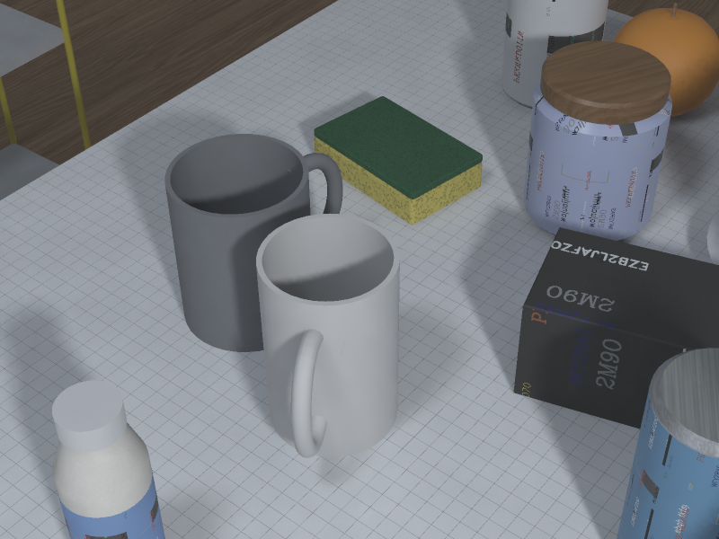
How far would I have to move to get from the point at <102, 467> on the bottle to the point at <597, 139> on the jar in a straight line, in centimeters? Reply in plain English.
About 36.9cm apart.

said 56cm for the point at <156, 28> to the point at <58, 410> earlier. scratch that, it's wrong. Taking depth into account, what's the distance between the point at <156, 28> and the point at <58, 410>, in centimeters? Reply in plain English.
Roughly 246.3cm in a straight line.

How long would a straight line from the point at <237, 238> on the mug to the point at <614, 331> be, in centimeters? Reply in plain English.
My estimate is 20.9cm.

